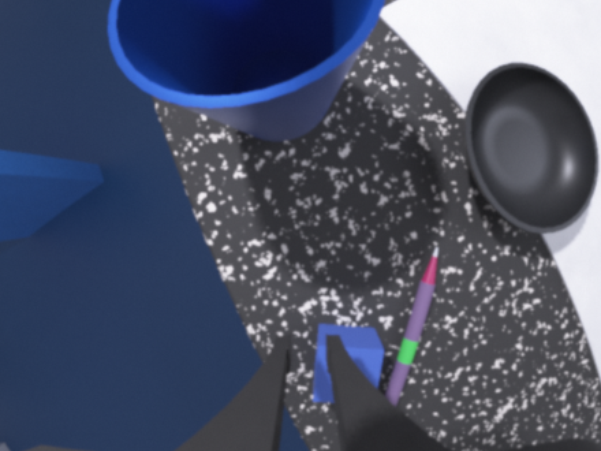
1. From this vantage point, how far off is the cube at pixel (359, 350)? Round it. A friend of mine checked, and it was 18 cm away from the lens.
18 cm, going by the figure you gave.
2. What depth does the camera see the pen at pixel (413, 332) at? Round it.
That's 21 cm.
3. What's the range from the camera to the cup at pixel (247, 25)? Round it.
The camera is 17 cm from the cup at pixel (247, 25).
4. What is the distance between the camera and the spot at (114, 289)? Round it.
136 cm.
